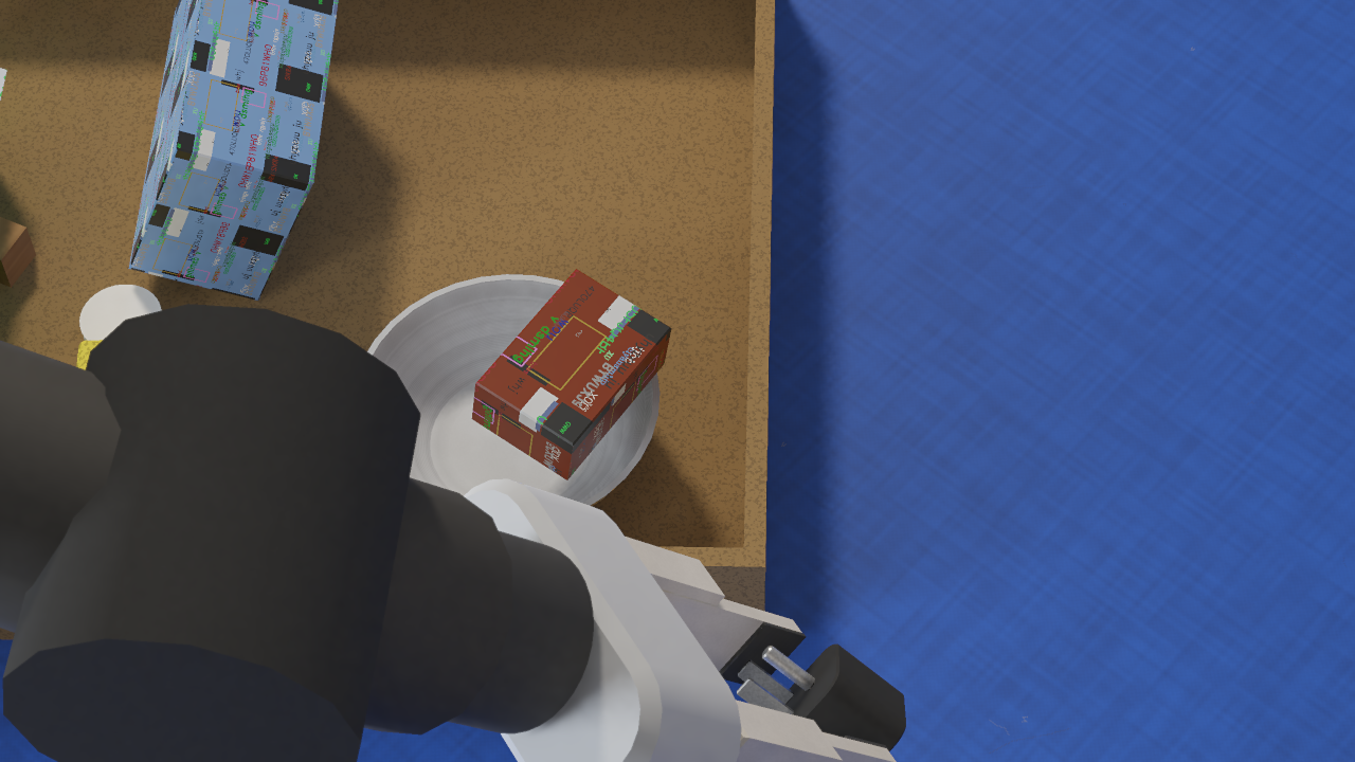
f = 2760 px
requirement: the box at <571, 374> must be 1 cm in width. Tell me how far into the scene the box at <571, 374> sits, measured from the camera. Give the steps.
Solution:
True size ≈ 5.7 cm
Endpoints: (521, 331), (620, 414)
Apparent size = √((620 - 521)² + (414 - 331)²) = 129 px
Distance from the camera = focal length × true size / apparent size = 2760 × 5.7 / 129 = 122.0 cm
